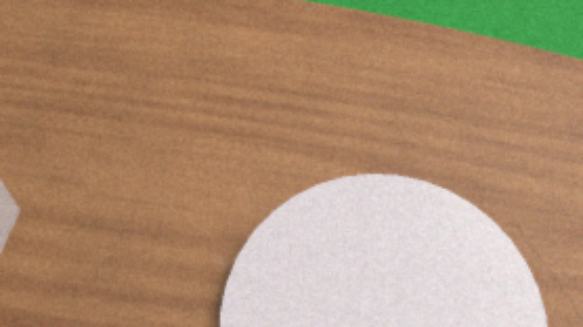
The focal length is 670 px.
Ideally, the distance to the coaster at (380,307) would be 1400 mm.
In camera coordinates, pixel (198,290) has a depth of 189 mm.
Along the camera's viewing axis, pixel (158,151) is 208 mm out.
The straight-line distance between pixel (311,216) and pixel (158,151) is 52 mm.
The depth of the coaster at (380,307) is 188 mm.
